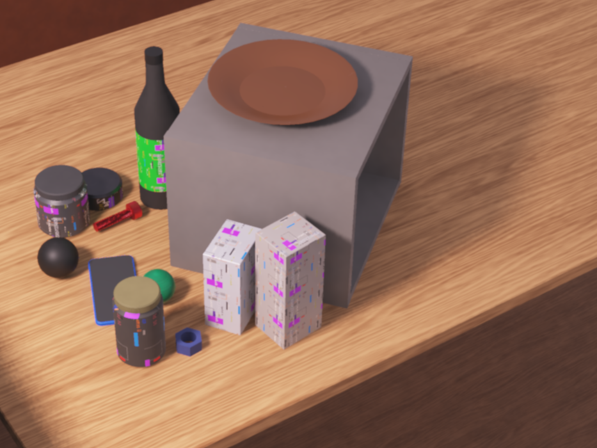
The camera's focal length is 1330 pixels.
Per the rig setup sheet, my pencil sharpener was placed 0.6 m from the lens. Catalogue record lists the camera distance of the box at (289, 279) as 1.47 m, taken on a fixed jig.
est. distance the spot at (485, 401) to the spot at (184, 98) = 0.8 m
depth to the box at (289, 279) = 1.47 m
